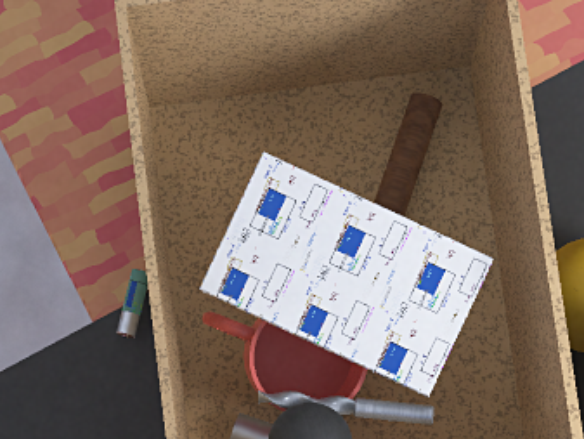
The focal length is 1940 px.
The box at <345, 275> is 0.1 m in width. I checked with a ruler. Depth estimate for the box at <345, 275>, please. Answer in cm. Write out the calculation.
True size = 10.0 cm (as stated)
Edges: (314, 342), (378, 205)
Size in the image = sqrt((378 - 314)**2 + (342 - 205)**2) = 151 px
Depth = focal length * true size / size in the image = 1940 * 10.0 / 151 = 128.5 cm
